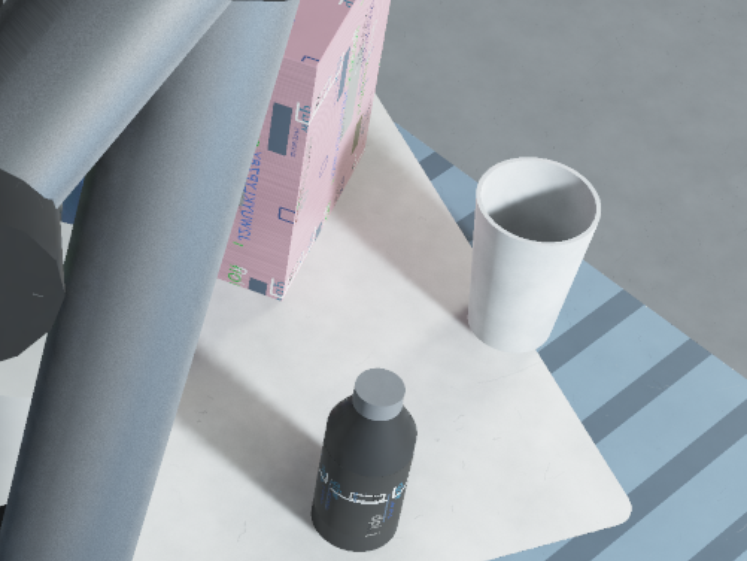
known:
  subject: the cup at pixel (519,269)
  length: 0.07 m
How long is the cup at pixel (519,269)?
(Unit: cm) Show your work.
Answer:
True size ≈ 7.0 cm (given)
Answer: 7.0 cm
